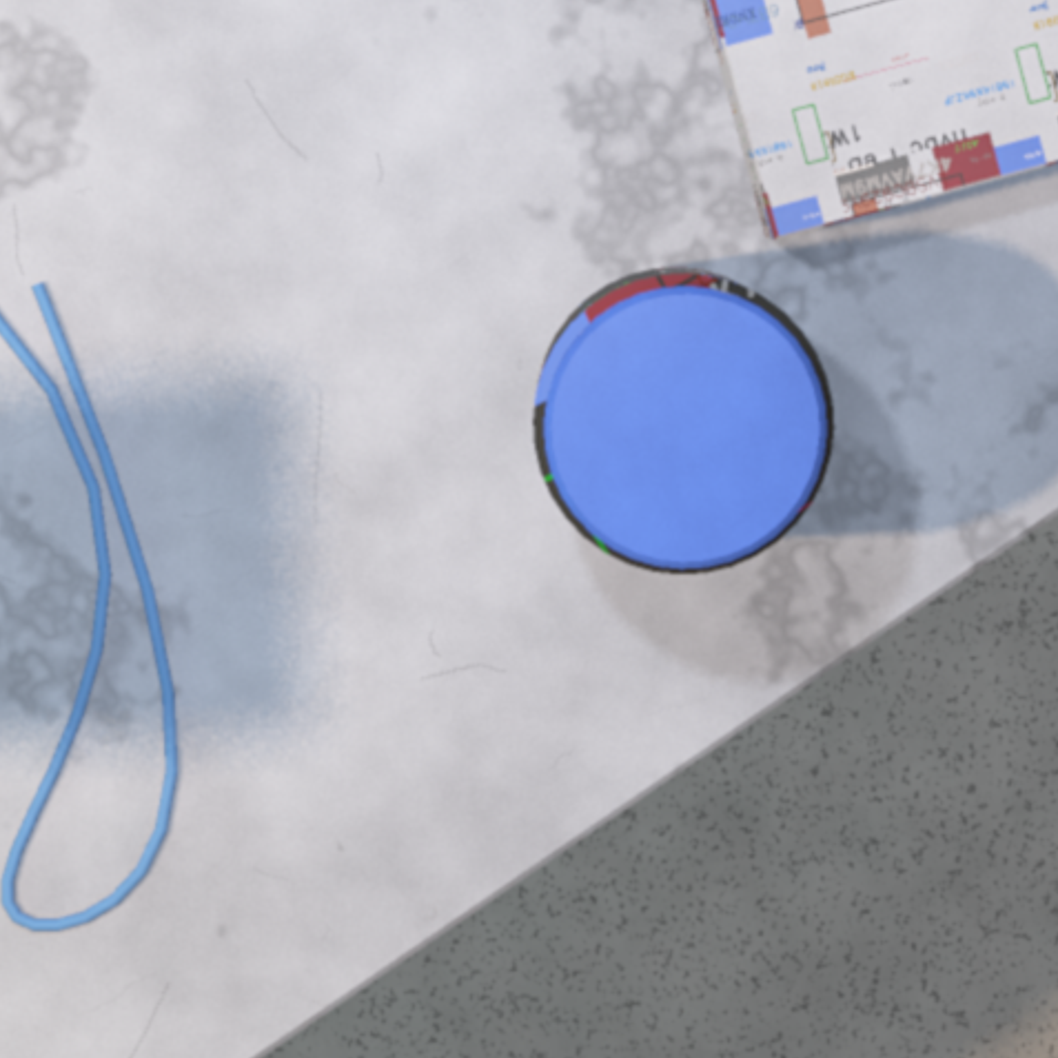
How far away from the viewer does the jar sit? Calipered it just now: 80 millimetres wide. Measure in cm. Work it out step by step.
True span = 8.0 cm (as stated)
Endpoints: (546, 355), (817, 491)
Span in pixels = √((817 - 546)² + (491 - 355)²) = 303 px
Focal length ≈ 4320 px
Depth = focal length × true span / span in pixels = 4320 × 8.0 / 303 = 114.1 cm
